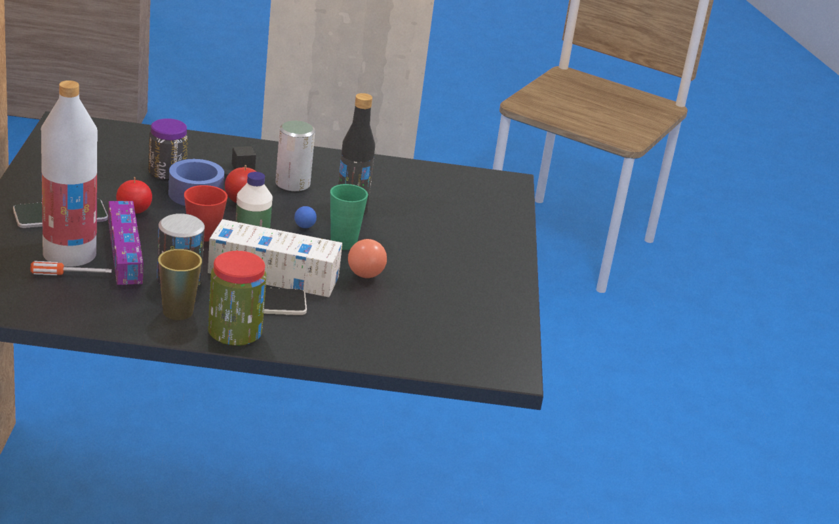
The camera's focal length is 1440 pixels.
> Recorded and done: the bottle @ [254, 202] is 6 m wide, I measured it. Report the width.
It looks closer to 6cm, so I'd double-check that 6 m.
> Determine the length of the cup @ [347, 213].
12cm
